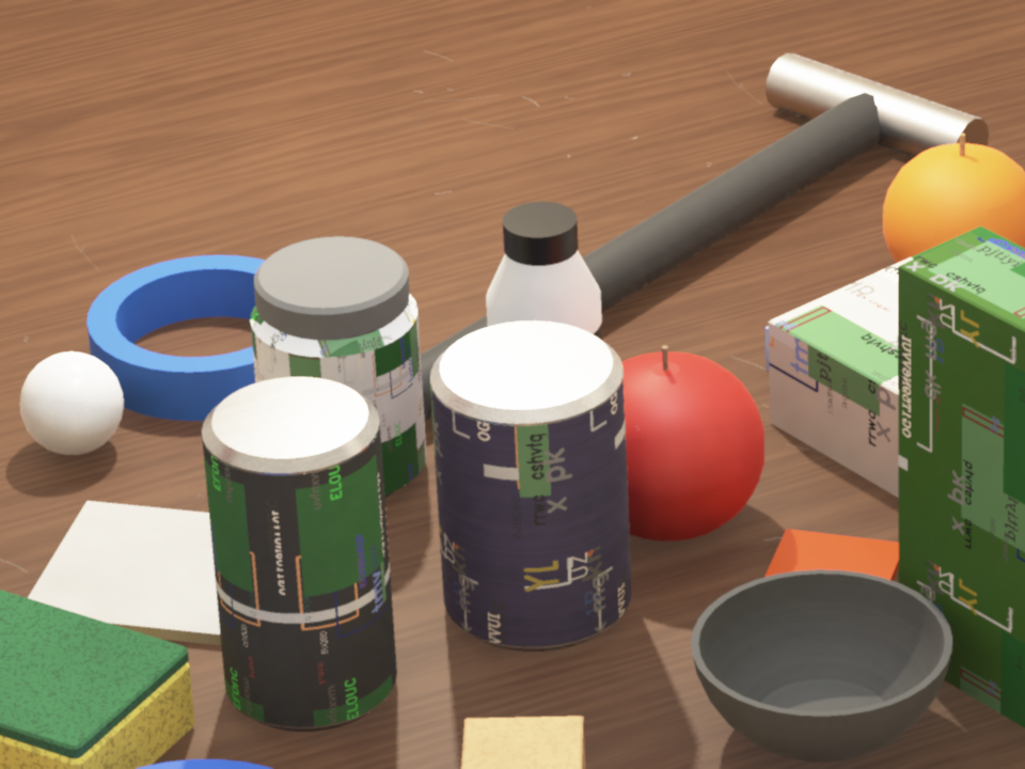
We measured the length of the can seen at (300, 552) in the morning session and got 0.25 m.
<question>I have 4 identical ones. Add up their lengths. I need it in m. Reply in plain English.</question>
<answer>That comes to 1 m.</answer>
